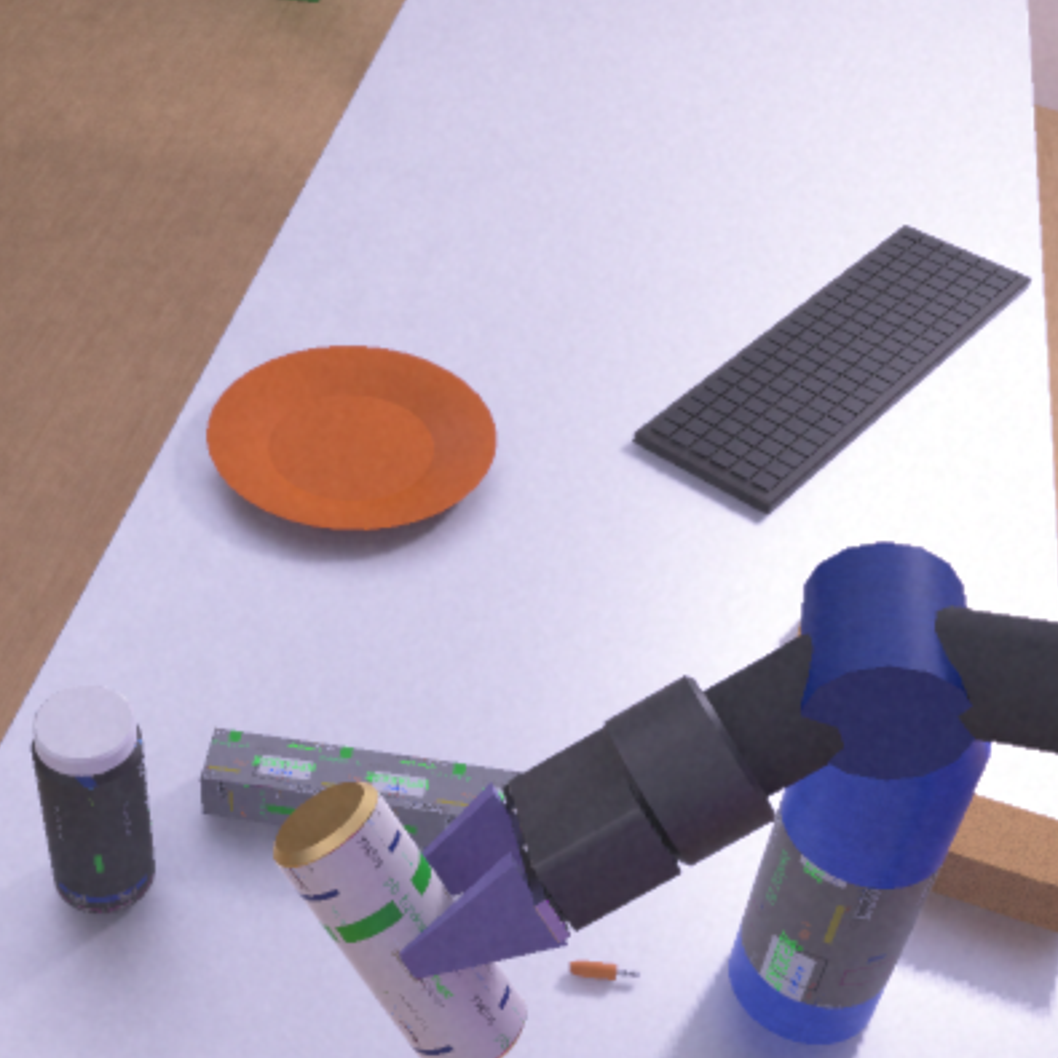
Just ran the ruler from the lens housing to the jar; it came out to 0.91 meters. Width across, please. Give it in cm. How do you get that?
Depth = 91.0 cm (your figure)
Endpoints: (40, 804), (147, 794)
Apparent span = √((147 − 40)² + (804 − 794)²) = 107 px
Focal length ≈ 1650 px
Physical span = depth × apparent span ÷ focal length = 91.0 × 107 ÷ 1650 = 5.9 cm
